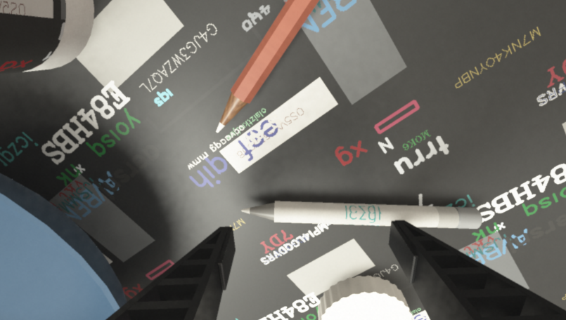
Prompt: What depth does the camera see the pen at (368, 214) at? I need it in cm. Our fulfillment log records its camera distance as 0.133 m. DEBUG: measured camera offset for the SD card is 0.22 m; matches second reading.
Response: 13.3 cm.

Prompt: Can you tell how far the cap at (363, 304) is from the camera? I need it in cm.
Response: 15.3 cm.

